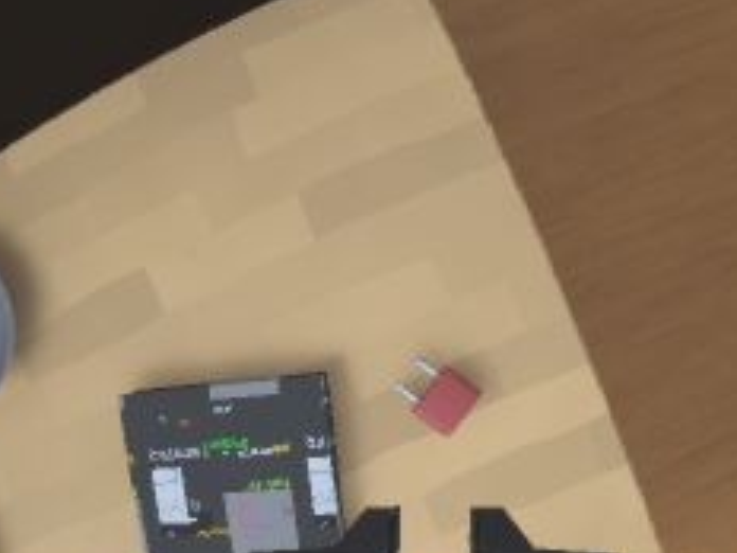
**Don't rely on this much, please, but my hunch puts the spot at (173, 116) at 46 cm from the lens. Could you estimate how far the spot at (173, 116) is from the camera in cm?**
The camera is 46.9 centimetres from the spot at (173, 116).

